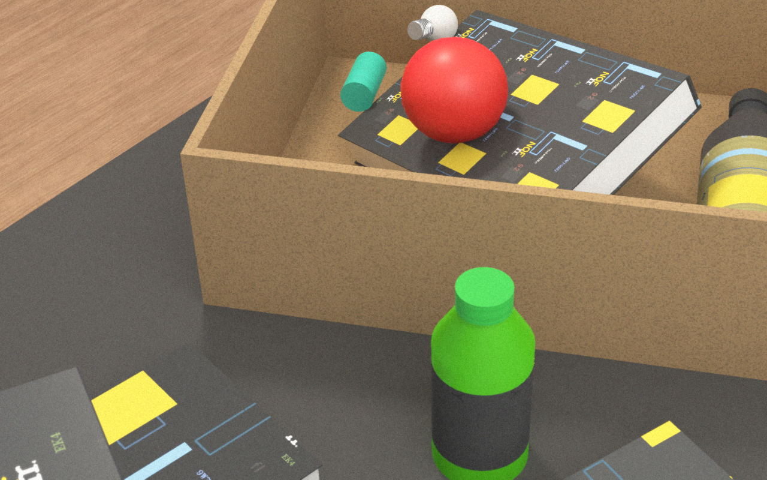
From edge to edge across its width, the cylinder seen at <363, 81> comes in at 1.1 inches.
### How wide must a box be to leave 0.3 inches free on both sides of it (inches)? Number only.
1.7

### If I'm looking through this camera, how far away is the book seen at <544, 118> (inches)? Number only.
41.5

